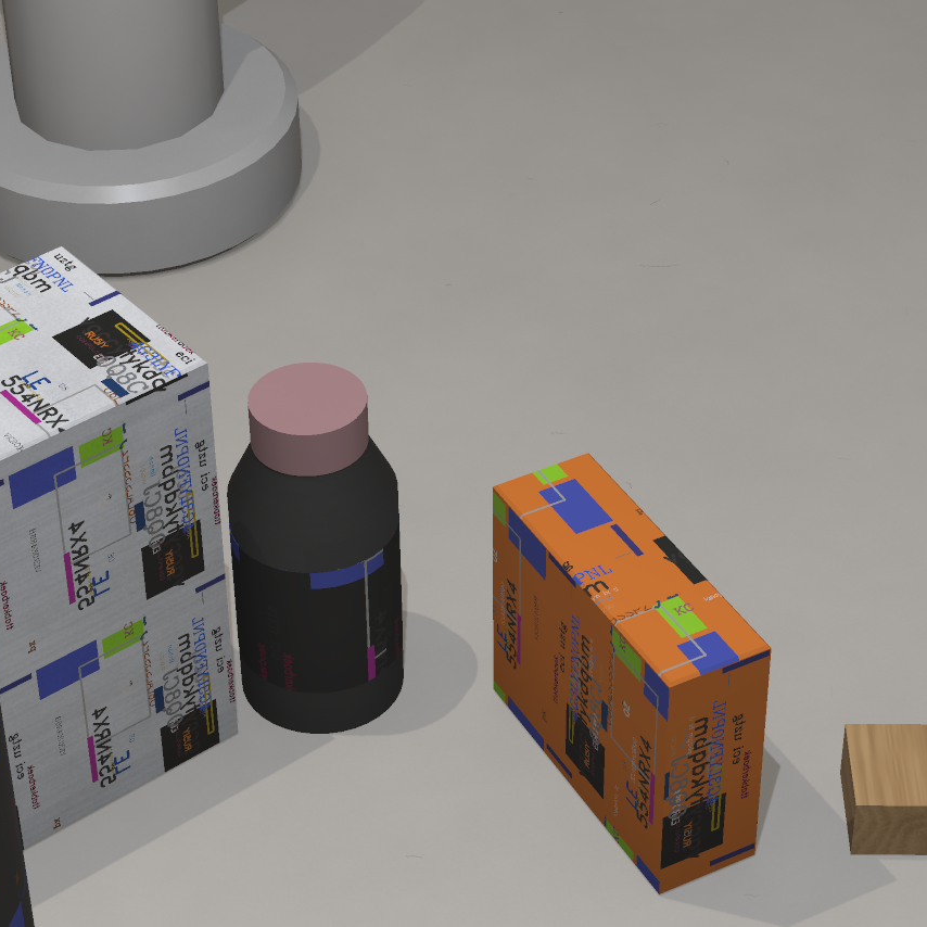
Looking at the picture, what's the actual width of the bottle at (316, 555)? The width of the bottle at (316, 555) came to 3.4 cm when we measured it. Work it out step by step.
Actual span = 3.4 cm, as given
There's nothing to calculate: the width is 3.4 cm.
